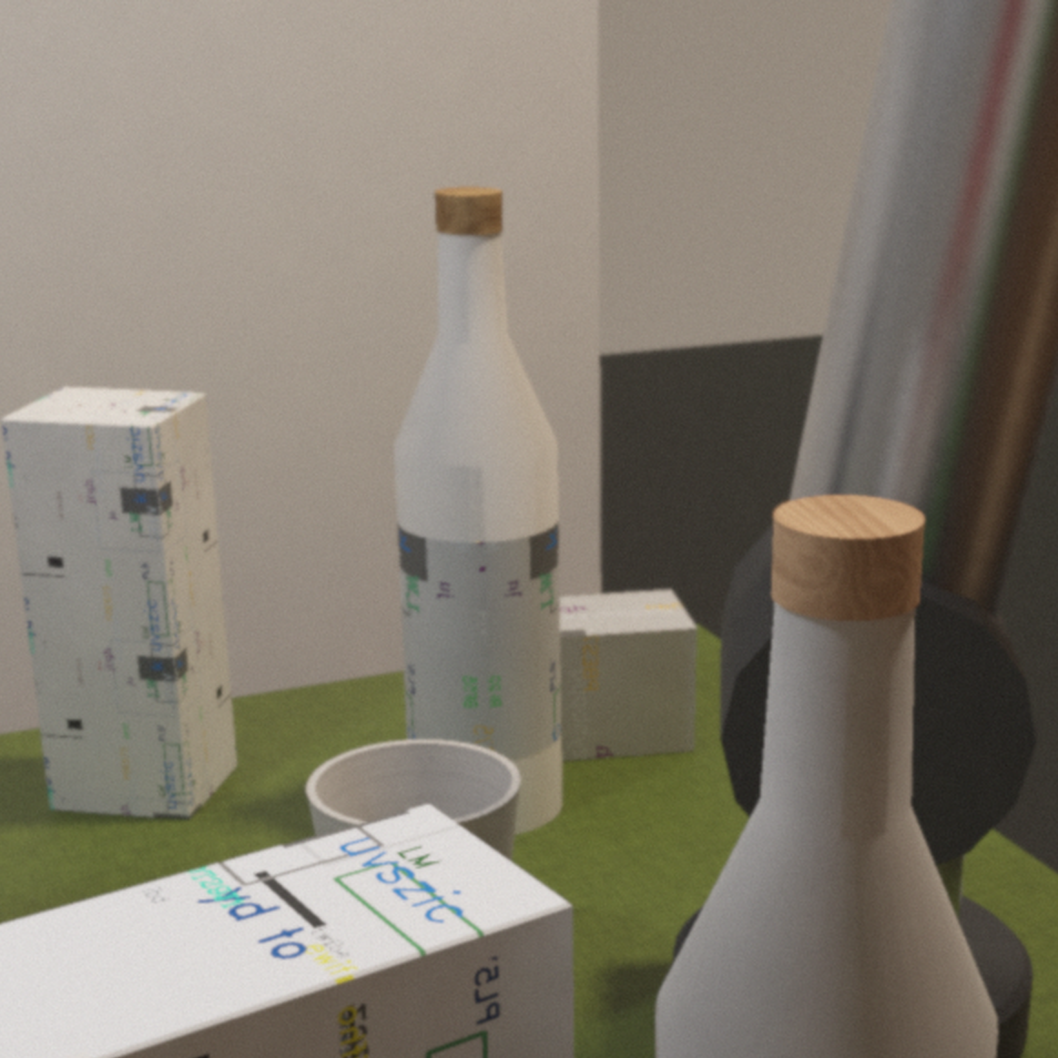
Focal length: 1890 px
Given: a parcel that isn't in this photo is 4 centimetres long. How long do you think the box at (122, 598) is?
Maybe 21 centimetres.

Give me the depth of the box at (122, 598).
Looks like 89 centimetres.

